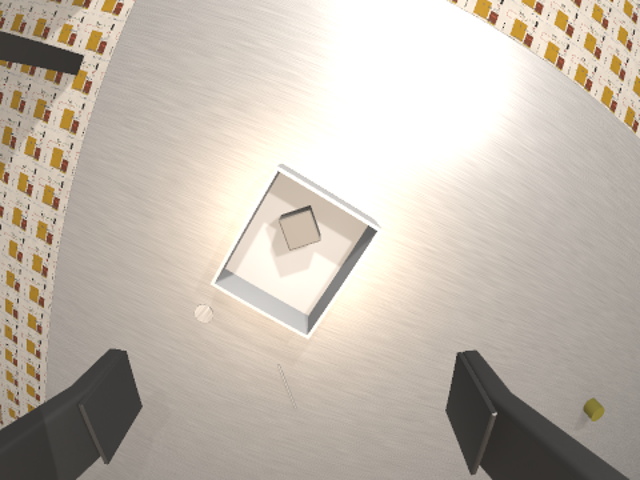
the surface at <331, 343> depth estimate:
16.8 inches
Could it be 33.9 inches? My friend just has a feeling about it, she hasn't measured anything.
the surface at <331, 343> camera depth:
16.8 inches
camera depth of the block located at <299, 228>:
14.1 inches
